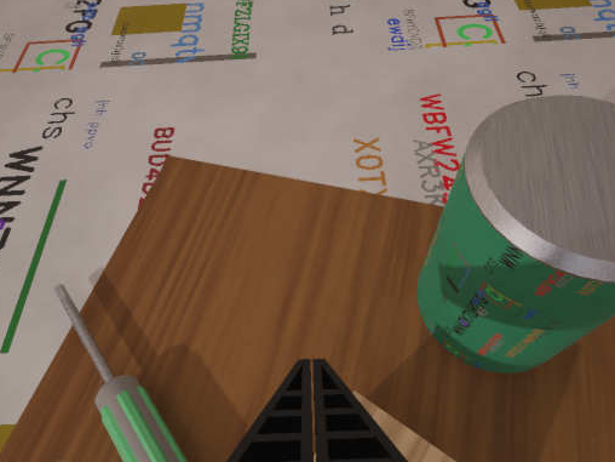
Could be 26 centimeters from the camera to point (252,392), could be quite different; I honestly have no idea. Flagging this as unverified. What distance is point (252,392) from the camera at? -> 21.3 centimeters
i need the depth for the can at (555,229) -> 12.6 centimeters
